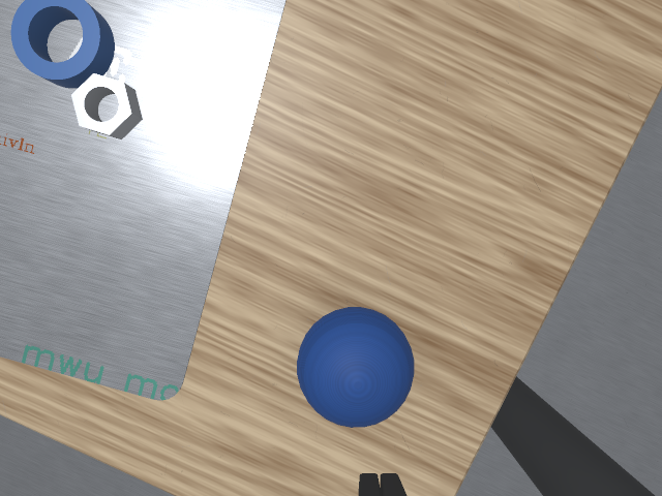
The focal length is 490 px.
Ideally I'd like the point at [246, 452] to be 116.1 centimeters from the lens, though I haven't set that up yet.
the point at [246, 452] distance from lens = 31.9 centimeters
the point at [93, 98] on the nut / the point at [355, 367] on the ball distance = 22.2 centimeters
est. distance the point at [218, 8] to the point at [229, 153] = 8.8 centimeters
